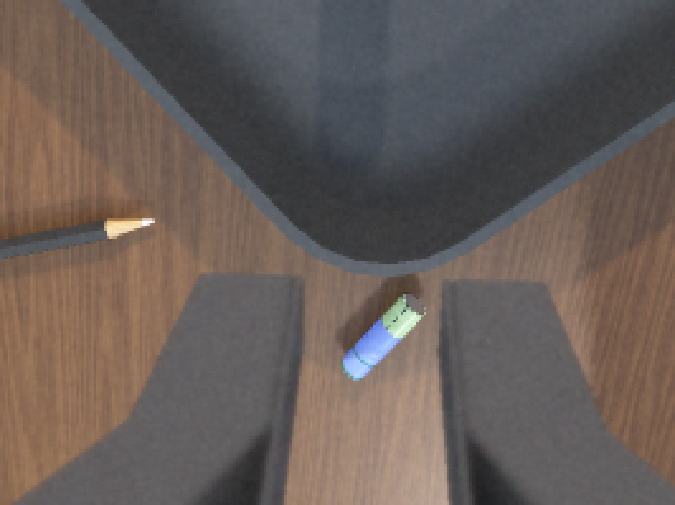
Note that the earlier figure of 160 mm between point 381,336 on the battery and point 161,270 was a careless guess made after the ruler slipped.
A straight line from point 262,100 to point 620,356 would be 224 mm long.
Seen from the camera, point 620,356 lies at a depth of 485 mm.
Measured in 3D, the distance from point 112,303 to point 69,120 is 98 mm.
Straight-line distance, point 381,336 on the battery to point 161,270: 112 mm.
